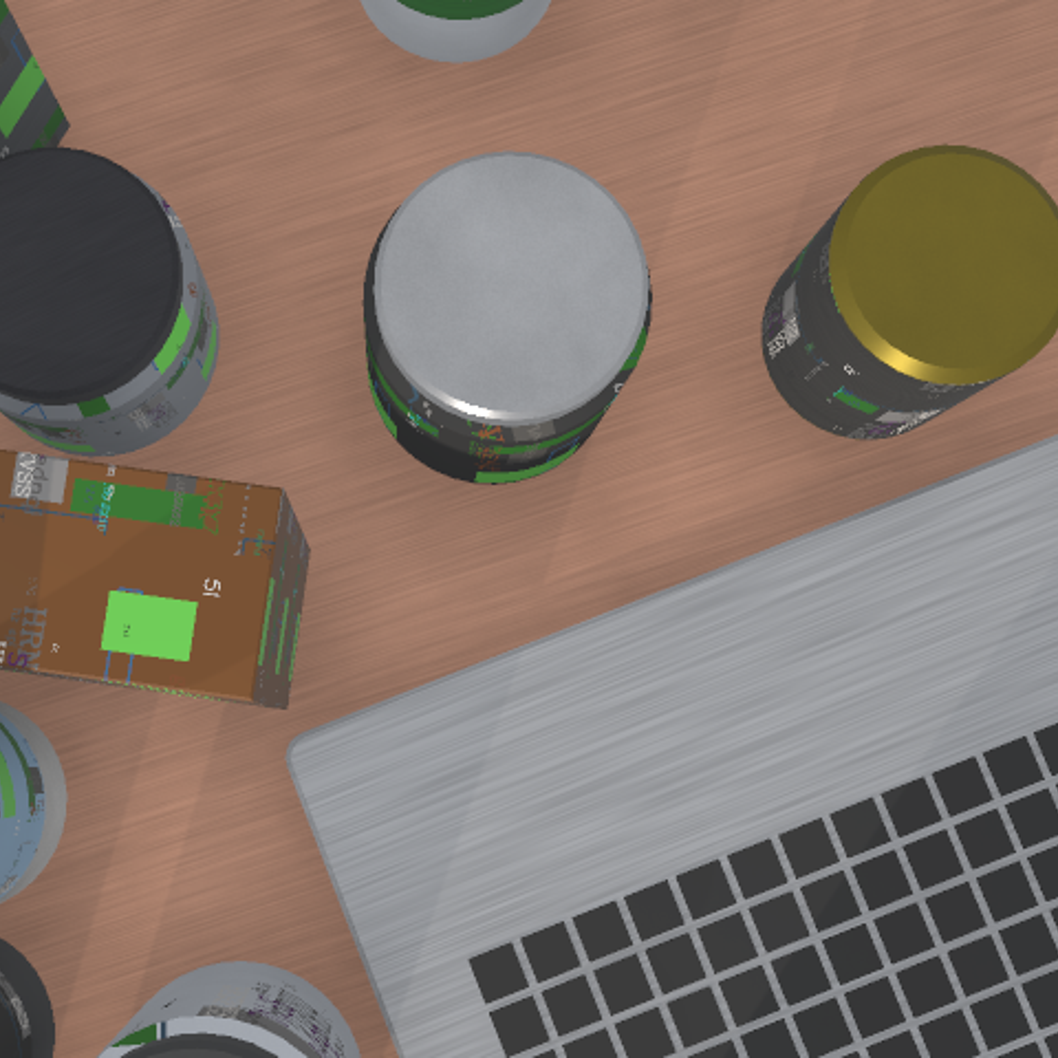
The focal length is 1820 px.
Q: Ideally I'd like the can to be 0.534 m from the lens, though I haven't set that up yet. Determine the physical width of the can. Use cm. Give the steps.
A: Depth ≈ 54.5 cm
Opposite edges: (854, 191), (974, 394)
Size in the image = √((974 - 854)² + (394 - 191)²) = 236 px
True size = depth × size in the image / focal length = 54.5 × 236 / 1820 = 7.1 cm
